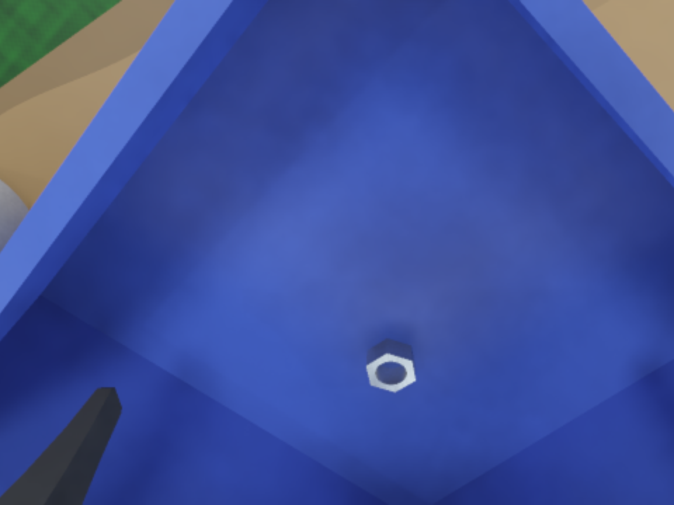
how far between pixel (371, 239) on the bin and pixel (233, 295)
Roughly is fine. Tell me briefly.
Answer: It's about 3 centimeters.
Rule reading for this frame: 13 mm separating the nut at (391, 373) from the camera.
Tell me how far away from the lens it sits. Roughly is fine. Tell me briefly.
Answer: 13 mm can't be right. It looks like about 13 centimeters.
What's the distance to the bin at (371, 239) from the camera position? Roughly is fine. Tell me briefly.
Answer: I'd say 11 centimeters.
